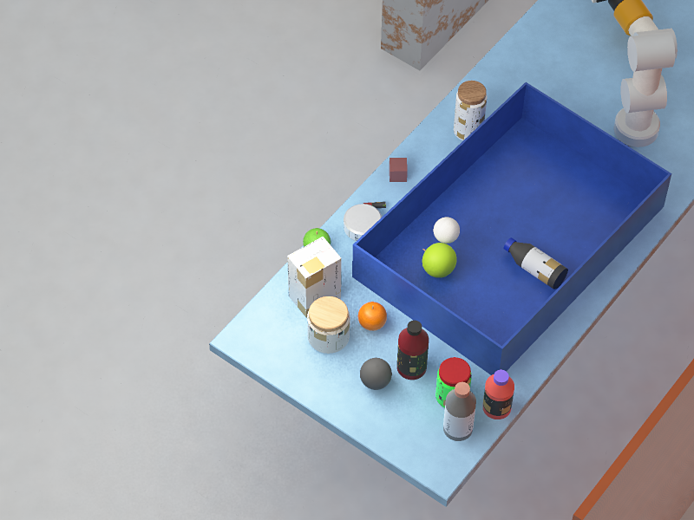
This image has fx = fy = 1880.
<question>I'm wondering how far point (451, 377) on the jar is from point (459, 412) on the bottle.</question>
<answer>approximately 0.09 metres</answer>
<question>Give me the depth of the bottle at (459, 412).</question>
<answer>approximately 3.75 metres</answer>
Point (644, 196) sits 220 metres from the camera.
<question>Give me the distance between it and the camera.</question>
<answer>It looks closer to 4.2 metres, so I'd double-check that 220 metres.</answer>
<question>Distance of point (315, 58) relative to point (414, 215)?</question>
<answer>approximately 1.28 metres</answer>
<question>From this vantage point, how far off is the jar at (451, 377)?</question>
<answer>approximately 3.8 metres</answer>
